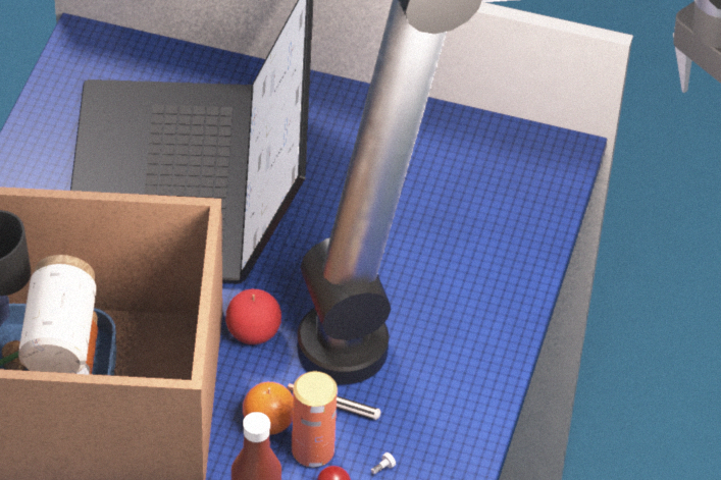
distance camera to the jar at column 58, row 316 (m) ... 3.15
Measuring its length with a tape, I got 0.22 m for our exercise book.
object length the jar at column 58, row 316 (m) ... 0.15
